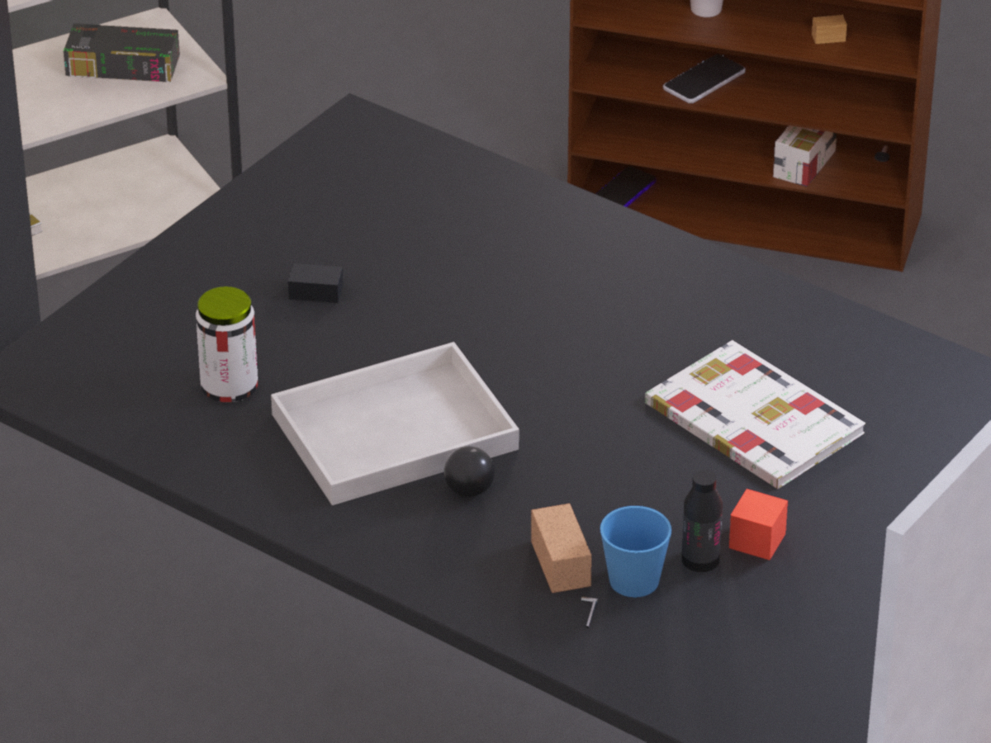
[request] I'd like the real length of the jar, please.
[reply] ~16 cm
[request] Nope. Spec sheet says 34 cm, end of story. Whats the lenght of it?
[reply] 34 cm
